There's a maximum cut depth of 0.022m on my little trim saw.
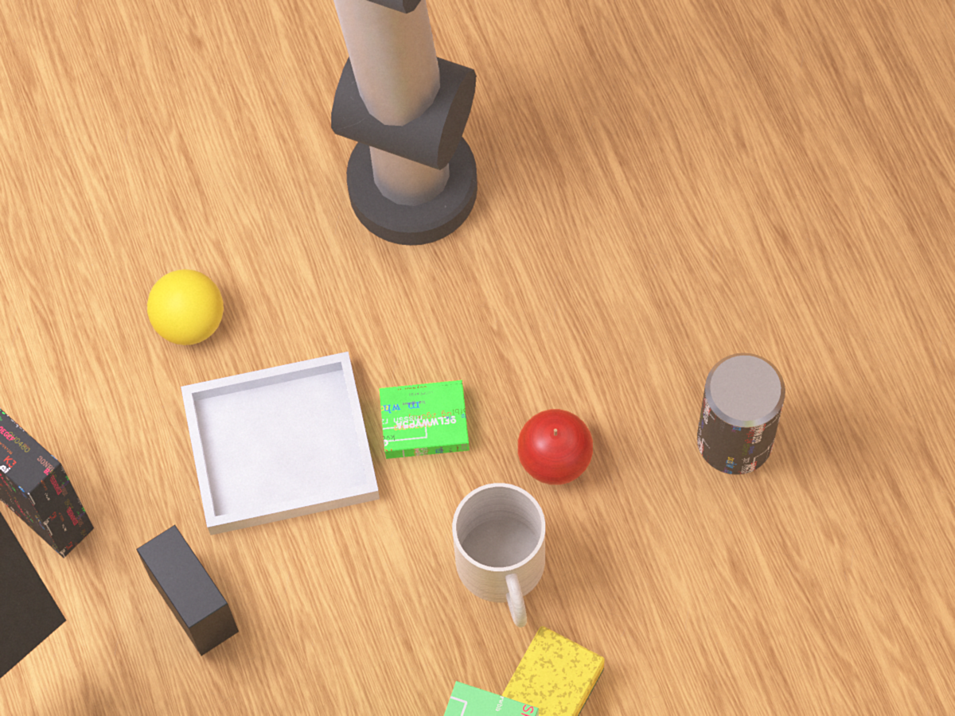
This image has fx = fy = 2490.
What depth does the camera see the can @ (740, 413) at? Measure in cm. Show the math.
Real size ~ 6.4 cm
Edge pixels: (702, 404), (778, 423)
Size in pixels = sqrt((778 - 702)**2 + (423 - 404)**2) = 78 px
Distance = focal length * real size / size in pixels = 2490 * 6.4 / 78 = 204.3 cm
